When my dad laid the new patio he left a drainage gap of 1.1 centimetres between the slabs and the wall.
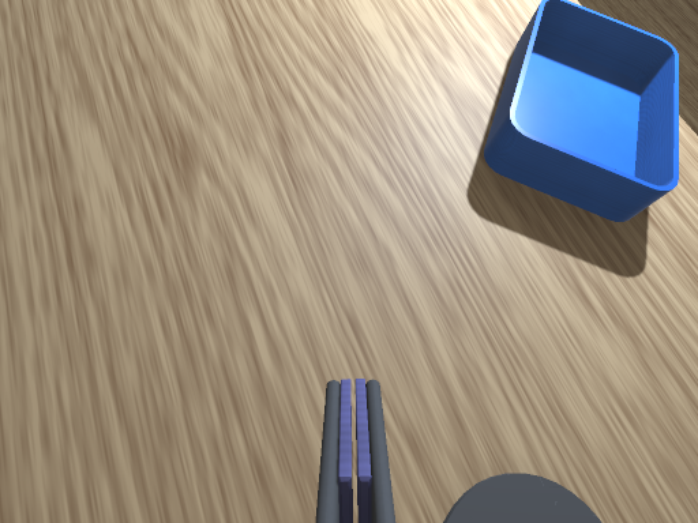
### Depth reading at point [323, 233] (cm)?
25.5 centimetres

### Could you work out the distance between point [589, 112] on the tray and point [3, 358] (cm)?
41.5 centimetres

